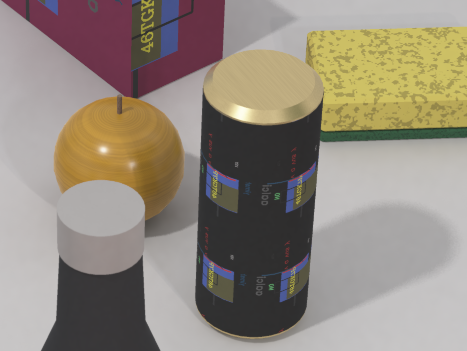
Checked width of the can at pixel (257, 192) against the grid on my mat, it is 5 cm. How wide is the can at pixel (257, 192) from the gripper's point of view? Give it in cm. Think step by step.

Actual size ~ 5.0 cm, as given
No estimate is needed, so the answer is 5.0 cm.
